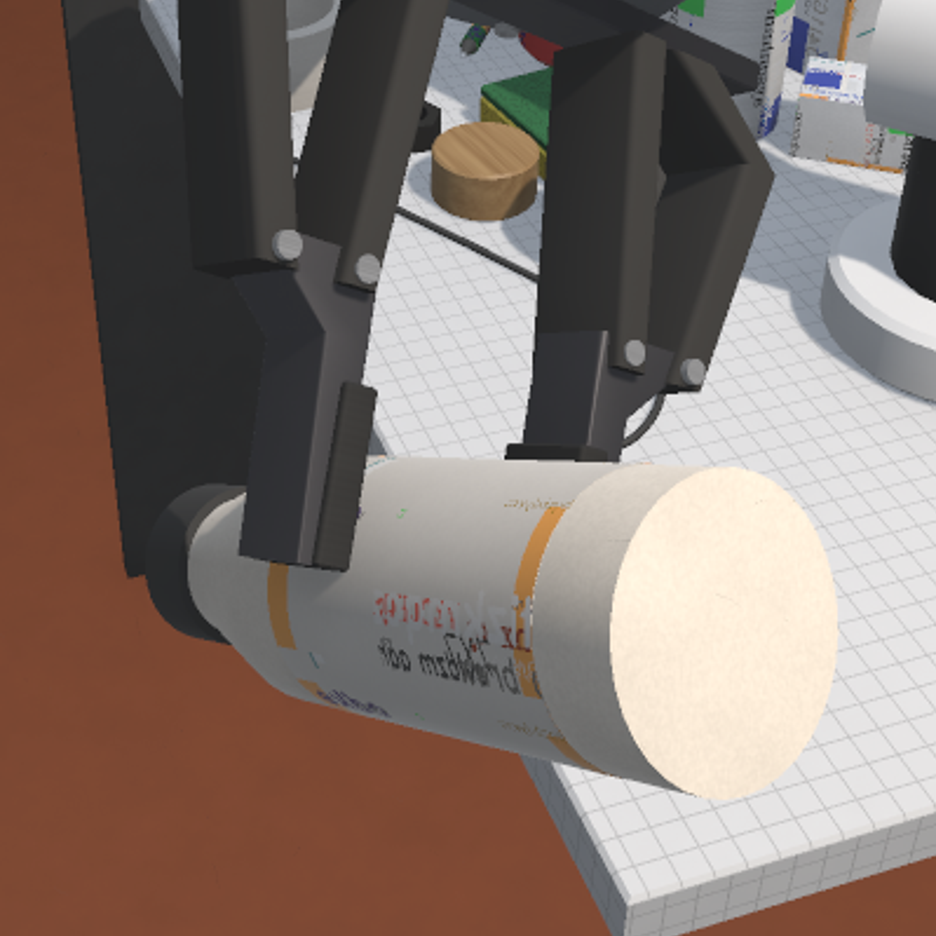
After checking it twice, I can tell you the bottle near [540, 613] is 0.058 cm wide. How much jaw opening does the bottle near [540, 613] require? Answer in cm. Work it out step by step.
0.058 cm can't be right, so I'll go by the picture.
Distance ≈ 25.2 cm
Edges: (460, 738), (525, 461)
Size in the image = sqrt((525 - 460)^2 + (738 - 461)^2) = 285 px
Focal length ≈ 1740 px
Real size = distance * size in the image / focal length = 25.2 * 285 / 1740 = 4.1 cm
